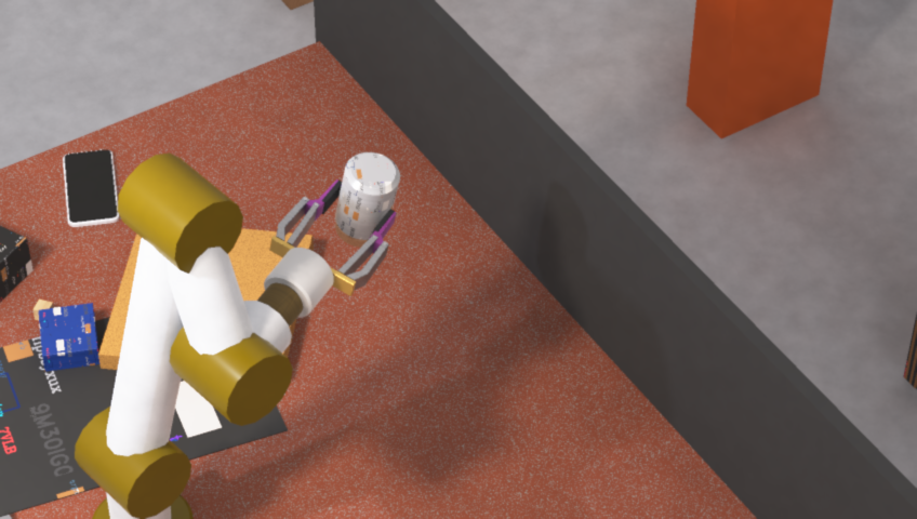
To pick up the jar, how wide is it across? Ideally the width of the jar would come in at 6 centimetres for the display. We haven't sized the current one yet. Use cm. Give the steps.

Depth ≈ 277.2 cm
Opposite edges: (340, 193), (393, 206)
Apparent span = √((393 − 340)² + (206 − 193)²) = 55 px
Focal length ≈ 2370 px
Actual span = depth × apparent span / focal length = 277.2 × 55 / 2370 = 6.4 cm
